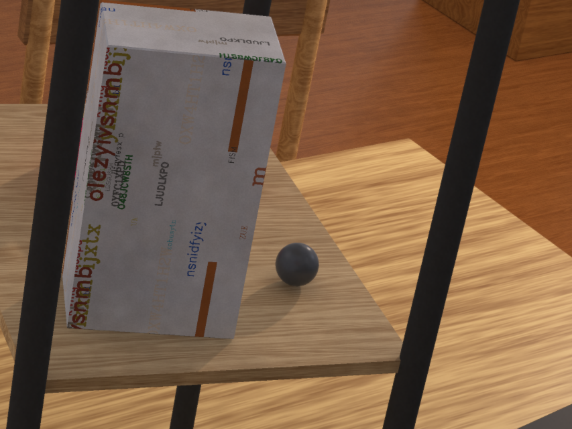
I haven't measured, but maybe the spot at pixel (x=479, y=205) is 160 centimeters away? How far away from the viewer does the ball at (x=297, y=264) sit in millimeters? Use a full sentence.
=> Along the camera's viewing axis, the ball at (x=297, y=264) is 1174 mm out.
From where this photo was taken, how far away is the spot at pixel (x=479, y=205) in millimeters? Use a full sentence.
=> The spot at pixel (x=479, y=205) is at a depth of 2018 mm.
